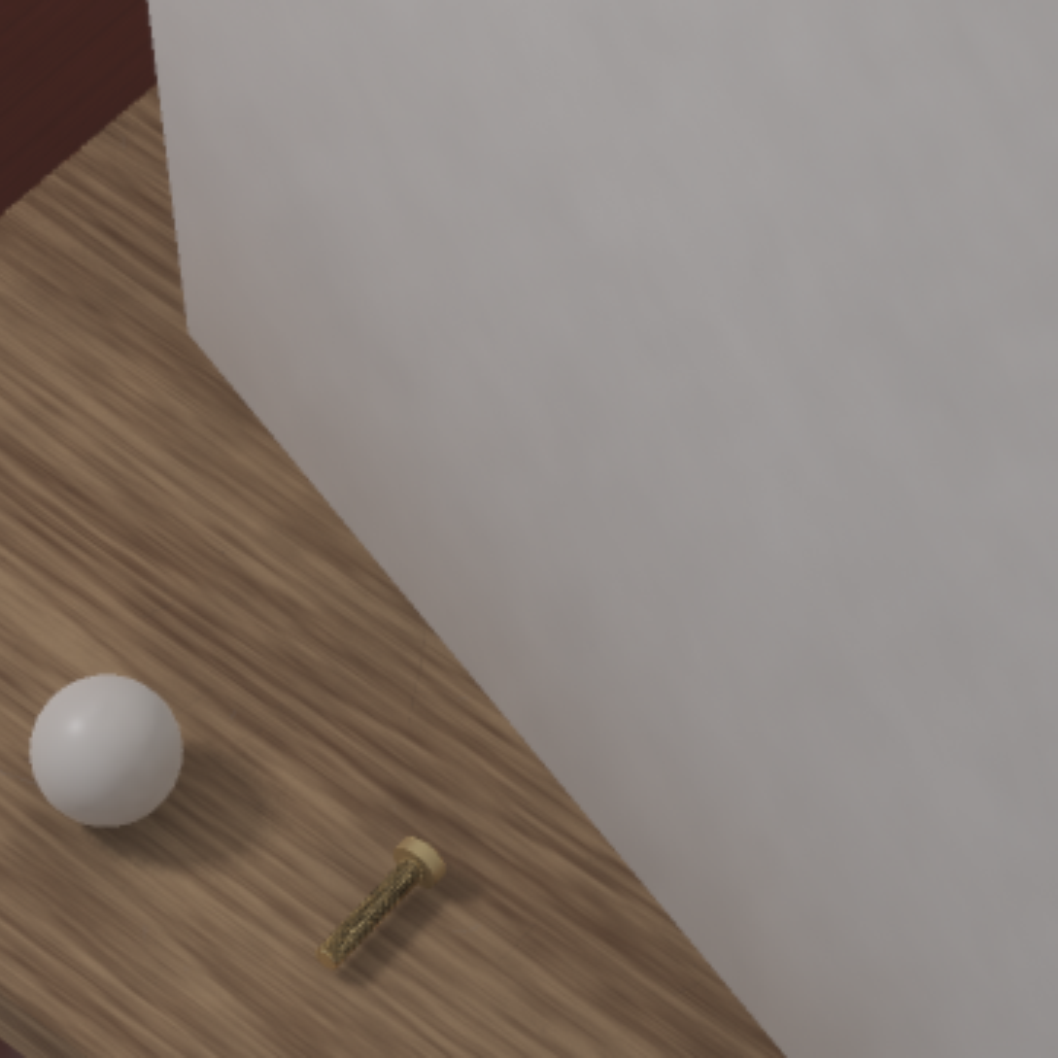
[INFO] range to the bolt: 2.56 meters
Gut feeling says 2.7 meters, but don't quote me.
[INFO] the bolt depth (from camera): 2.56 meters
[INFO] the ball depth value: 2.56 meters
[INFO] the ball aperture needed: 0.04 meters
